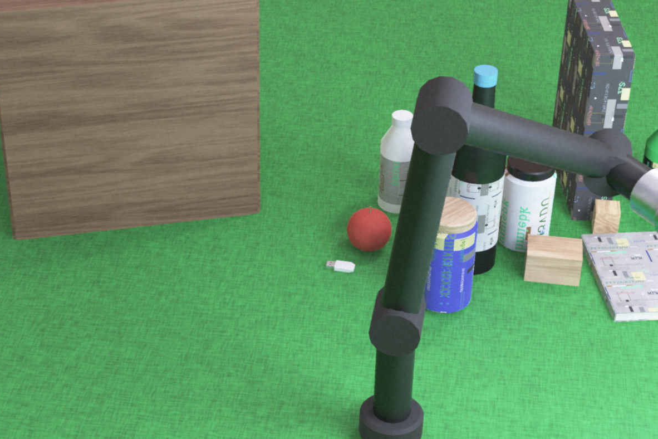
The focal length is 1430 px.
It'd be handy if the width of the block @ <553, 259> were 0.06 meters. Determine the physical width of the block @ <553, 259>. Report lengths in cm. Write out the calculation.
Depth ≈ 195.1 cm
Endpoints: (525, 257), (582, 262)
Size in pixels = √((582 - 525)² + (262 - 257)²) = 57 px
Real size = depth · size in pixels / focal length = 195.1 · 57 / 1430 = 7.8 cm
